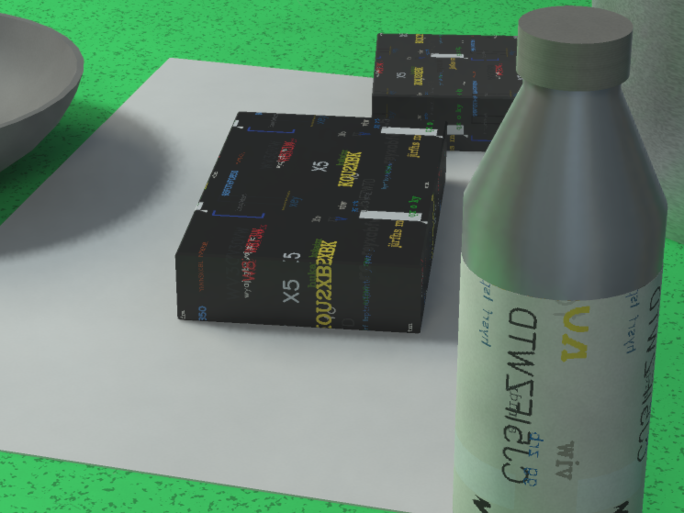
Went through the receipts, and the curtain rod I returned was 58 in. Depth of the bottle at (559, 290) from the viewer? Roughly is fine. 20 in.
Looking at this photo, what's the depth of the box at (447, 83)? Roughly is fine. 33 in.
